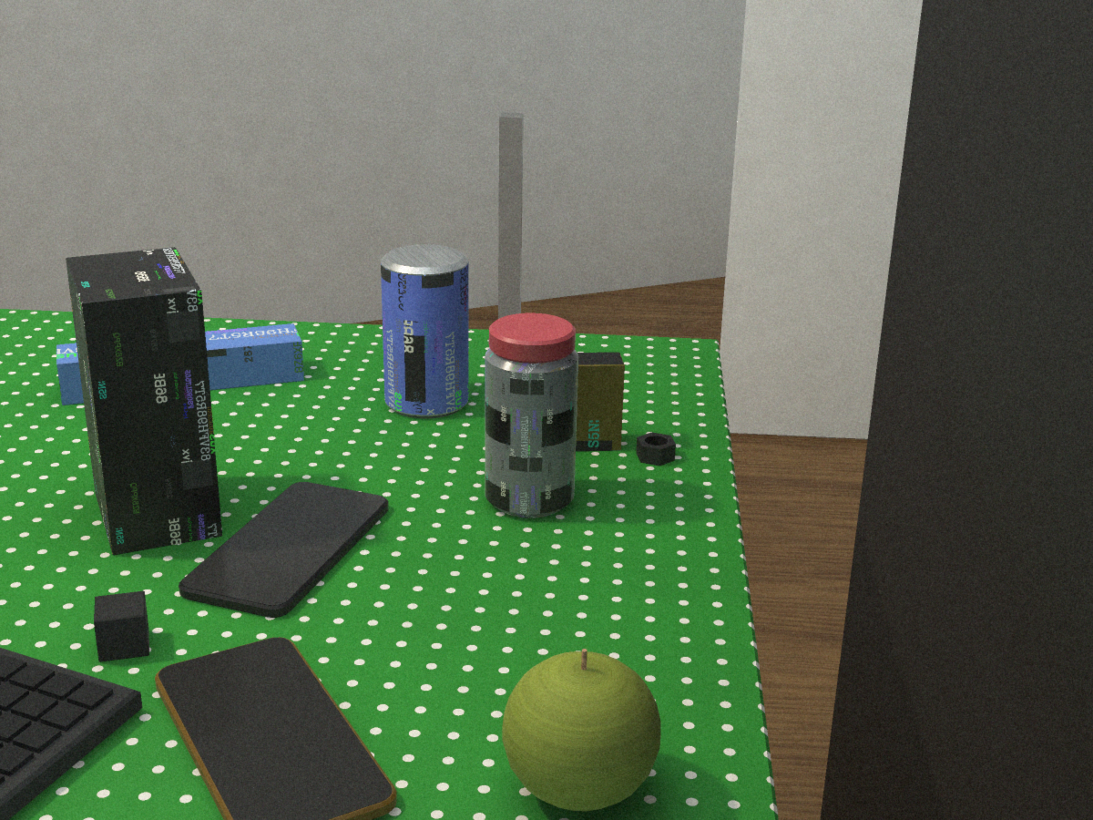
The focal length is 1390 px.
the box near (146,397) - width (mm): 77
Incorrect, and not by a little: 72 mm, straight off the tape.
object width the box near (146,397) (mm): 72
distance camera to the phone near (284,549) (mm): 808
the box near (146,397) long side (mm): 176
